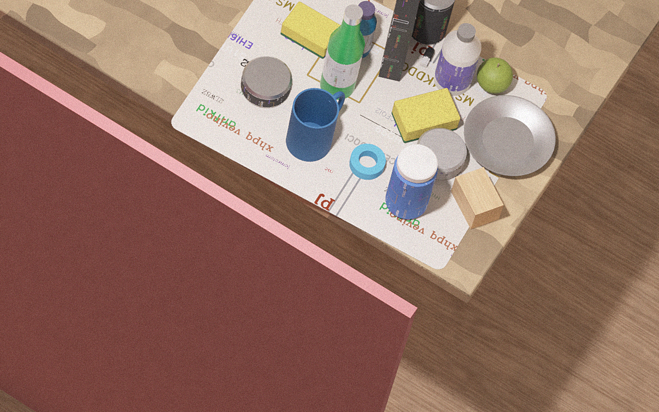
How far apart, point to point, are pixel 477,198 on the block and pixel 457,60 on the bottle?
roughly 0.24 m
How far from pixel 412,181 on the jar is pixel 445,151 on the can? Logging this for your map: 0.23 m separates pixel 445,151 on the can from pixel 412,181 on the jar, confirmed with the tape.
Using the given value, 0.23 m.
